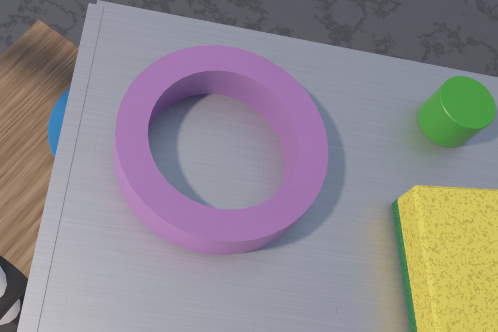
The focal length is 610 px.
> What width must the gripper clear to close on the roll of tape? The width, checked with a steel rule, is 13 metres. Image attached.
That 13 metres doesn't fit this picture. I'd estimate 0.106 metres.
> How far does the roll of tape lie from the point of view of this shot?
Close to 0.326 metres.
